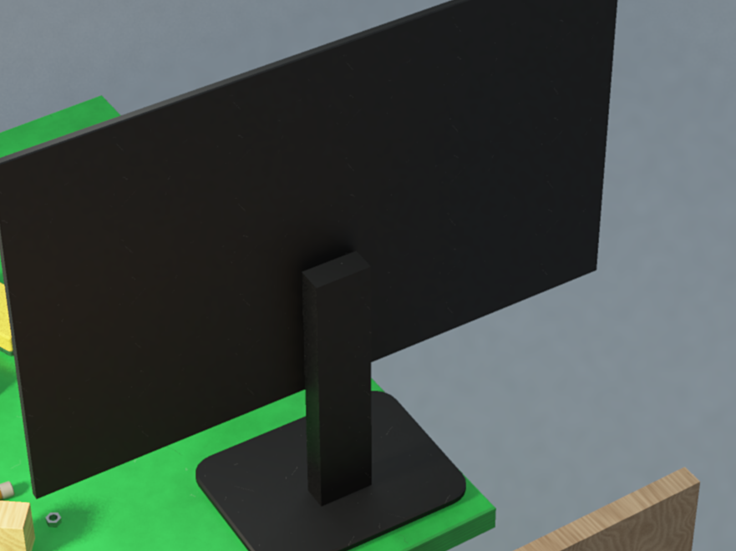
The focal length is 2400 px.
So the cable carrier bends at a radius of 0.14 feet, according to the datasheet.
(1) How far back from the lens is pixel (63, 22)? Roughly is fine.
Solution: 13 feet
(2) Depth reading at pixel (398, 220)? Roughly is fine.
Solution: 7 feet
